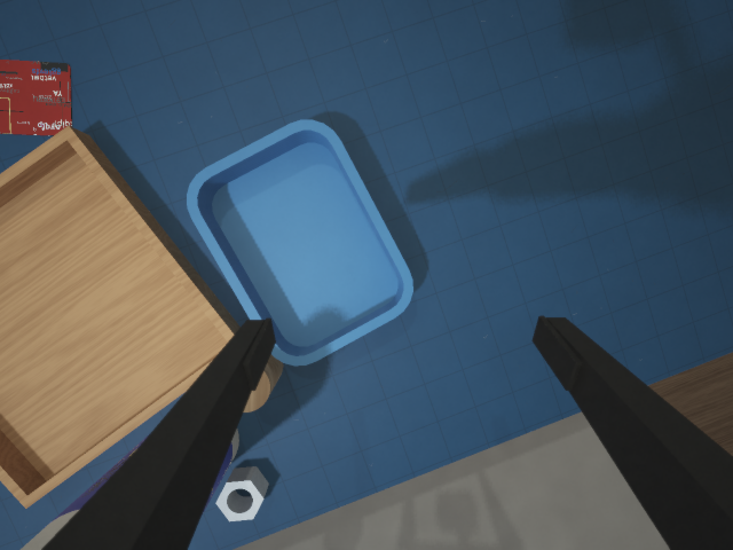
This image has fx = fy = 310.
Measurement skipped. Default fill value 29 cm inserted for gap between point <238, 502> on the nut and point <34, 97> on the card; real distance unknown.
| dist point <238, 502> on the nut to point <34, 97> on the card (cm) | 35.2 |
